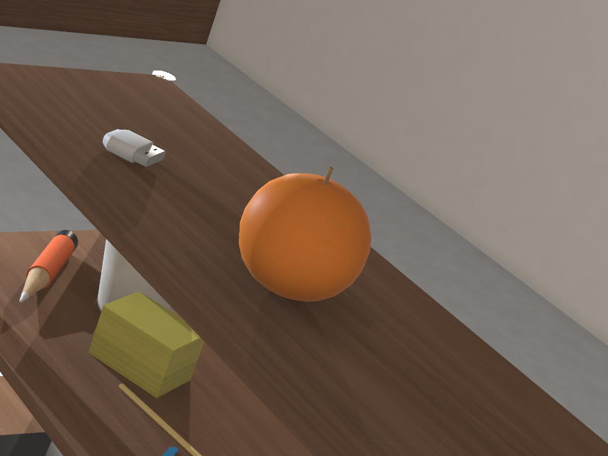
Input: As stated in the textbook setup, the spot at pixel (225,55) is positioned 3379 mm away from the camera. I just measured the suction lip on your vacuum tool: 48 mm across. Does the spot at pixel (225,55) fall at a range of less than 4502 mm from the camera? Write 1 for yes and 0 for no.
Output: 1
